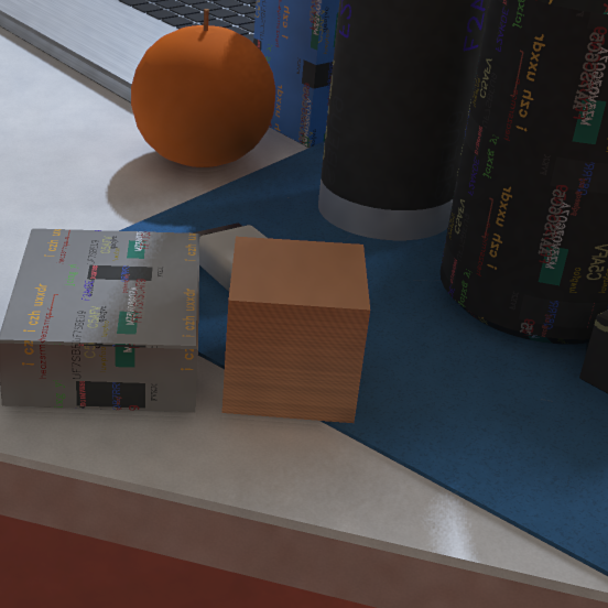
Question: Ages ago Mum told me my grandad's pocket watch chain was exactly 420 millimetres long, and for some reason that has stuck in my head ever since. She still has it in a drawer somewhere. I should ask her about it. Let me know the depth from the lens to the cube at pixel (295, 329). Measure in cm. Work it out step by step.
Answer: True size ≈ 4.6 cm
Edges: (226, 325), (366, 334)
Apparent size = √((366 − 226)² + (334 − 325)²) = 140 px
Focal length ≈ 1060 px
Depth = focal length × true size ÷ apparent size = 1060 × 4.6 ÷ 140 = 34.8 cm
